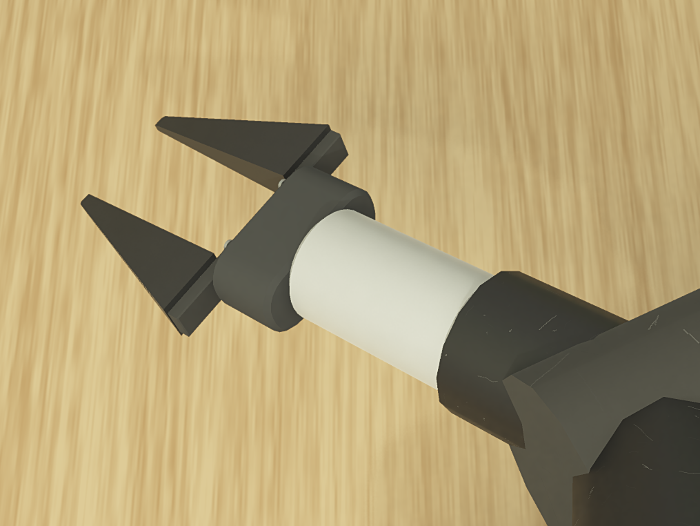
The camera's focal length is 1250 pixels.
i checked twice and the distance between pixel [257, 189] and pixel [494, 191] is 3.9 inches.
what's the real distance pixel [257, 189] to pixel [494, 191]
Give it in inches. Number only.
3.9
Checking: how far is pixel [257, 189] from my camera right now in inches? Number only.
20.5
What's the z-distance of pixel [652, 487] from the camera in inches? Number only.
10
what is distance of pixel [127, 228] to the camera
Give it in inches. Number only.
15.4
